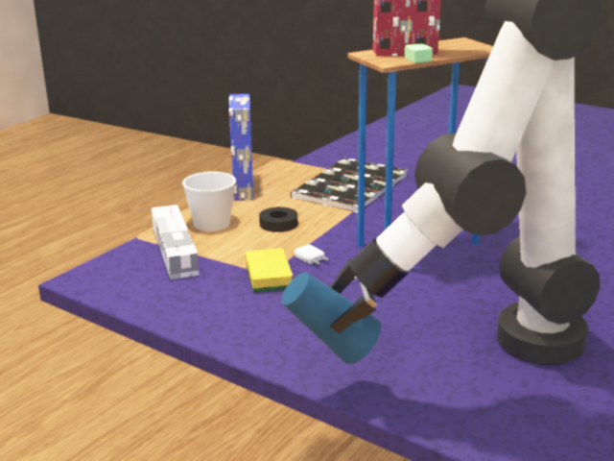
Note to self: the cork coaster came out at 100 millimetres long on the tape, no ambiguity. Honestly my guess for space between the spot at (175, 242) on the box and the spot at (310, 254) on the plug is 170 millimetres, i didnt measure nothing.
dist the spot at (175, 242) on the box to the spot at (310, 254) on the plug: 213 millimetres.
